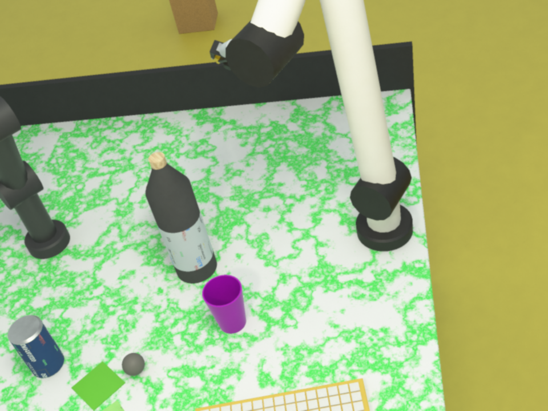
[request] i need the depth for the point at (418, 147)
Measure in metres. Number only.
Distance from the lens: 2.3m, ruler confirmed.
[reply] 2.3
